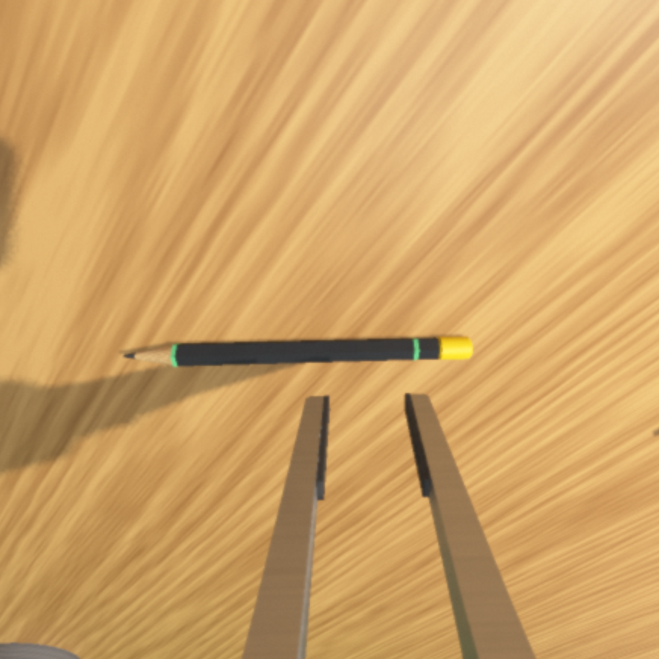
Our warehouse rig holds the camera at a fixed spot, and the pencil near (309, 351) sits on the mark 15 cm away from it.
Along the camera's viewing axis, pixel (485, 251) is 13.3 cm out.
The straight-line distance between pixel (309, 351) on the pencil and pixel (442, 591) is 27.3 cm.
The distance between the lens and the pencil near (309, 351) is 15 cm.
